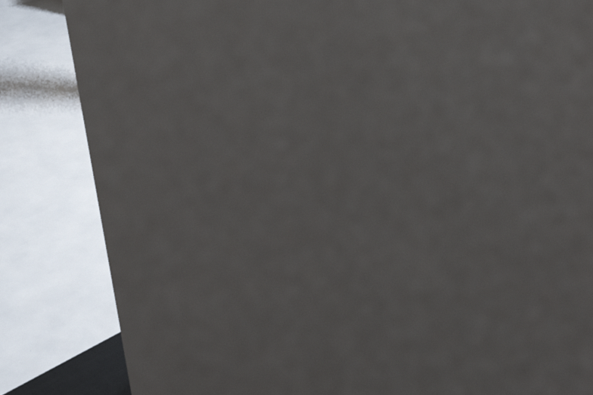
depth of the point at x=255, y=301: 627 mm
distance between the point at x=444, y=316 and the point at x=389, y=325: 27 mm
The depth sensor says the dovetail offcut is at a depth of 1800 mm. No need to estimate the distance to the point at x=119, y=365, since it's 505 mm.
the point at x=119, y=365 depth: 505 mm
